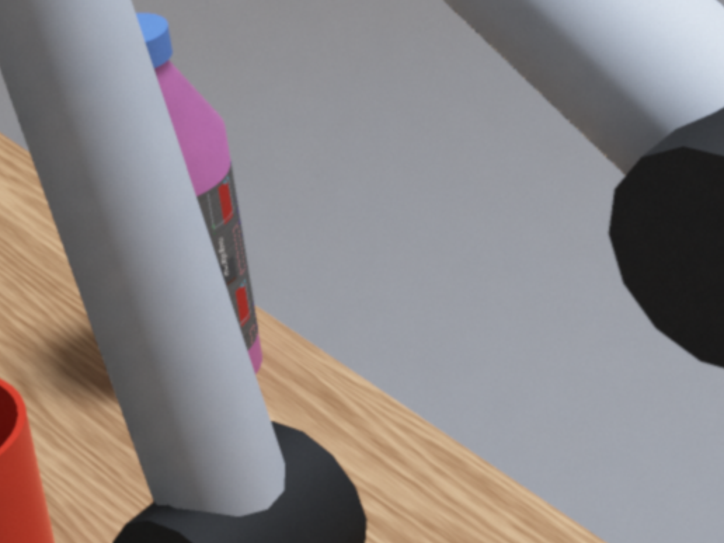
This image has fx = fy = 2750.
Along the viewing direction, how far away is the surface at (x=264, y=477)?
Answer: approx. 34.9 inches
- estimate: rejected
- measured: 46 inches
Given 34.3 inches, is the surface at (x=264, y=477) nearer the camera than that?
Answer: no
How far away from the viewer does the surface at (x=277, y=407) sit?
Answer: approx. 62.9 inches
